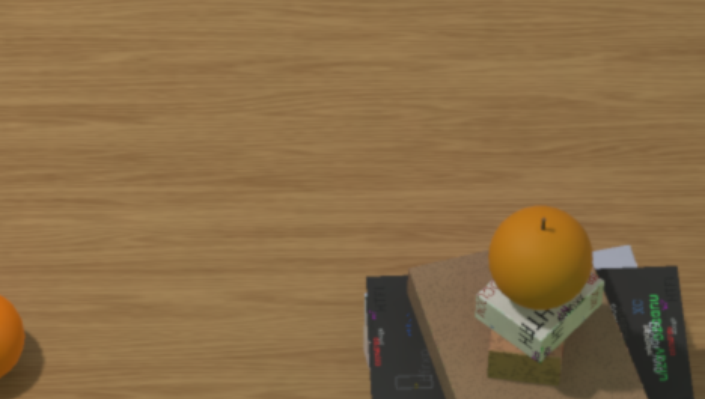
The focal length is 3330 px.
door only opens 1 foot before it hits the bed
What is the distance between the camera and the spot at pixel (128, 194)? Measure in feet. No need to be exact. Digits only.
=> 8
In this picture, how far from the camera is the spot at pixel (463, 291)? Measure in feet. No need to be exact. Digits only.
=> 7
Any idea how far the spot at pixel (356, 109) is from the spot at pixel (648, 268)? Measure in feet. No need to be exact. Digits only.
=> 1
